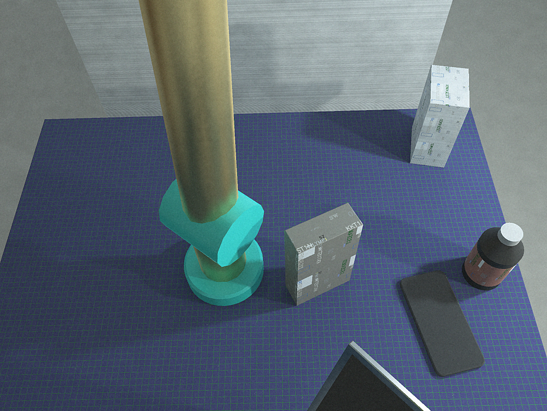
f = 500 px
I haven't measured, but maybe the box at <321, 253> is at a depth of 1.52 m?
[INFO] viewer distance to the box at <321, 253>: 0.66 m.
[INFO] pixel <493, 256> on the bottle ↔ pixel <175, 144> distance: 0.48 m.
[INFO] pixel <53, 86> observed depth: 2.12 m.
